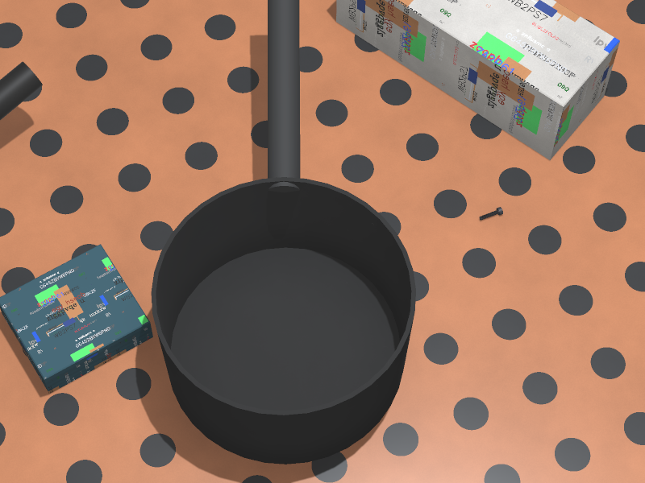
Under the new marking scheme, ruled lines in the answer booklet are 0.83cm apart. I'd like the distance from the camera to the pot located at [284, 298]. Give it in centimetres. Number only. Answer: 114.9
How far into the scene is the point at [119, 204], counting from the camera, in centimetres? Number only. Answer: 118.9
